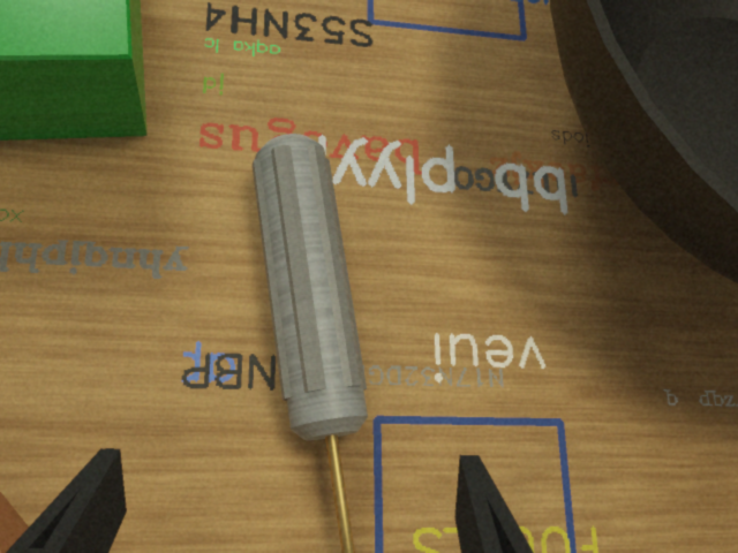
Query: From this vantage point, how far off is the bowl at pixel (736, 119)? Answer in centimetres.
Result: 24 cm
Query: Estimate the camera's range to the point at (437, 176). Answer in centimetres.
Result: 21 cm
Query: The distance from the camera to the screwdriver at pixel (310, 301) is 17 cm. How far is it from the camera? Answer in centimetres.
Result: 17 cm
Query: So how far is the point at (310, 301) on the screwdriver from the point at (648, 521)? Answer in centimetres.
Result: 11 cm
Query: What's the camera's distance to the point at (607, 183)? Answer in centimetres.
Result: 22 cm
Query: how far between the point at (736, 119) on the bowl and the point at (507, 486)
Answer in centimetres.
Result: 14 cm
